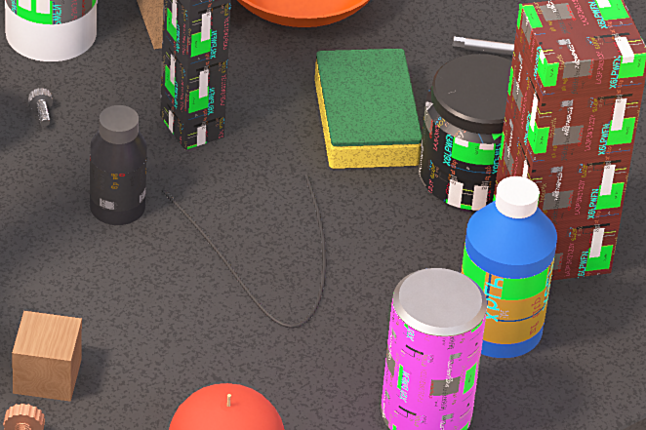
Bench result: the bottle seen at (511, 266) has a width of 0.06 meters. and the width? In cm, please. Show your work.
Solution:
Actual size = 6.0 cm (given)
There's nothing to calculate: the width is 6.0 cm.
